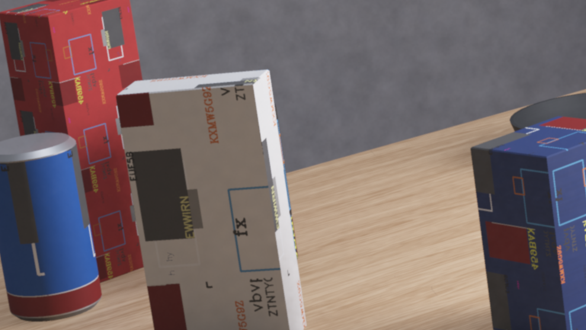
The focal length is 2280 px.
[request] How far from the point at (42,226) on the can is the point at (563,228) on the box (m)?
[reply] 0.39 meters
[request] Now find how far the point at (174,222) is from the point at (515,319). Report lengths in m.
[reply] 0.23 meters
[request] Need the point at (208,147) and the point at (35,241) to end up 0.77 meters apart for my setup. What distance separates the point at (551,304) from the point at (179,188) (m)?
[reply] 0.25 meters
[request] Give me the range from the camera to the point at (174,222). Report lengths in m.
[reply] 1.46 meters
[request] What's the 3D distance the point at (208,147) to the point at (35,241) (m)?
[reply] 0.2 meters
